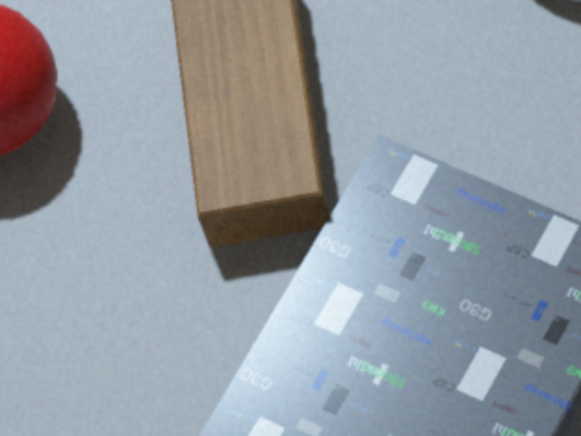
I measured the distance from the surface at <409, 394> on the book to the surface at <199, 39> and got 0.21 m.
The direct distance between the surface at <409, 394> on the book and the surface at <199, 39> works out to 0.21 m.
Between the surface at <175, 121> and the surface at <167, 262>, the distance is 0.08 m.
